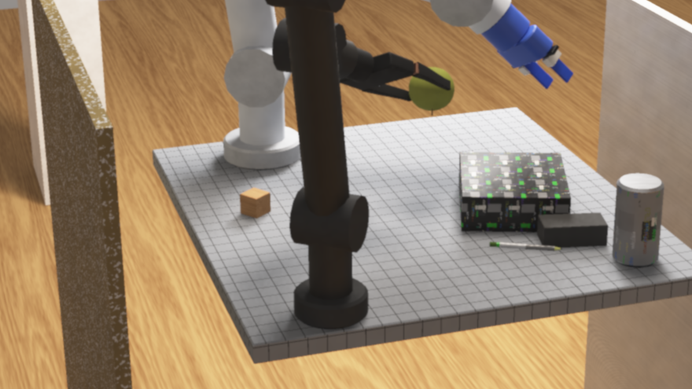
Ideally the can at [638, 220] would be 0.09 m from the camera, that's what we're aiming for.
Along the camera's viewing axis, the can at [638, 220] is 2.1 m out.
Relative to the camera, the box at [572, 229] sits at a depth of 2.18 m.
